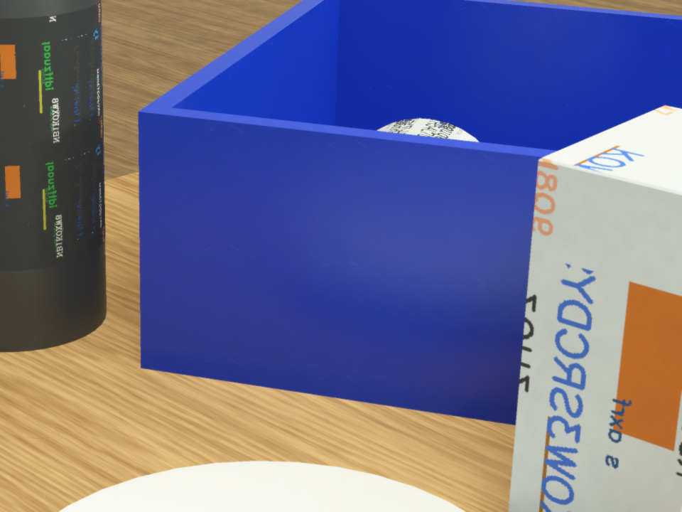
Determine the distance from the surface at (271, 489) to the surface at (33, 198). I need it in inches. Going straight from the surface at (271, 489) to the surface at (33, 198) covers 7.6 inches.
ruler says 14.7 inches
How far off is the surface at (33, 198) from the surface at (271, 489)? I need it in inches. Between the surface at (271, 489) and the surface at (33, 198), the distance is 14.7 inches.
